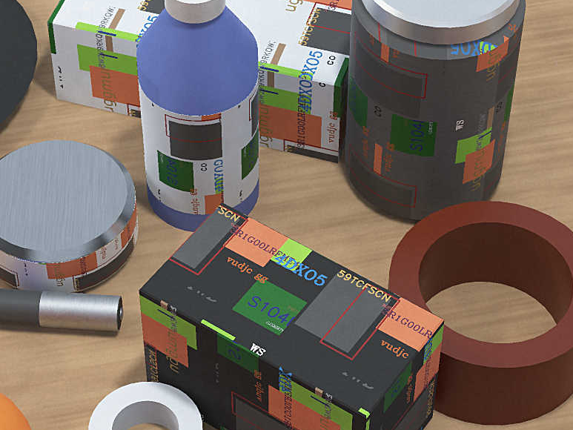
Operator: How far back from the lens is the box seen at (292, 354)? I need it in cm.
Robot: ~79.5cm.
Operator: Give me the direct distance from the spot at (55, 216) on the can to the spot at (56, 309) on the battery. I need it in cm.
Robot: ~5cm.
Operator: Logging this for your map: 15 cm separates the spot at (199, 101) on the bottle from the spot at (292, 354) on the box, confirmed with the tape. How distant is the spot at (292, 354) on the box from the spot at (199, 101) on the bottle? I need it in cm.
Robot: 15cm.
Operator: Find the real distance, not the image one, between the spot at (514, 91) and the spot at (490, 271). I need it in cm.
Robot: ~14.5cm.
